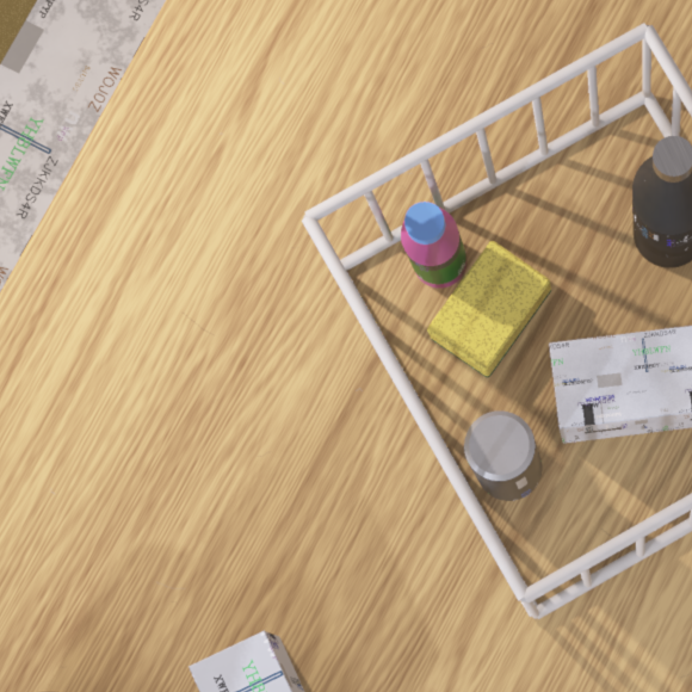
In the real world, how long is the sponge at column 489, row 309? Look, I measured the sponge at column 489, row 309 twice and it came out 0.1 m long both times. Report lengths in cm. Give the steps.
True size = 10.0 cm (as stated)
There's nothing to calculate: the length is 10.0 cm.
